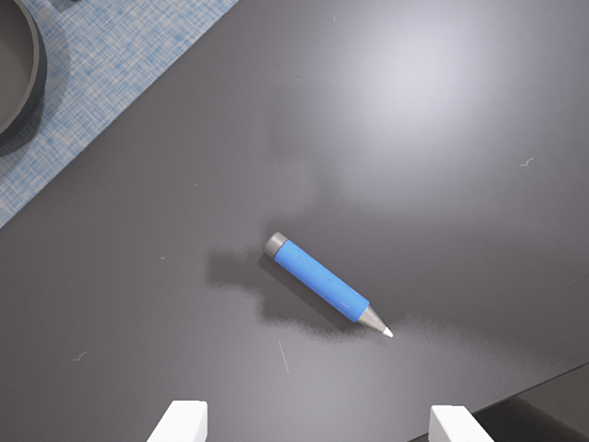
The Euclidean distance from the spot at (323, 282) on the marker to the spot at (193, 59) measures 16.8 centimeters.
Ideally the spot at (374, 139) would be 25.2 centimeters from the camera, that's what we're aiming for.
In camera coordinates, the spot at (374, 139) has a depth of 24.6 centimeters.
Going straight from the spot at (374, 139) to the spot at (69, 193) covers 19.5 centimeters.
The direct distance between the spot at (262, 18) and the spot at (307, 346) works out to 21.1 centimeters.
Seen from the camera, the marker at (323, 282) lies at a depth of 22.1 centimeters.
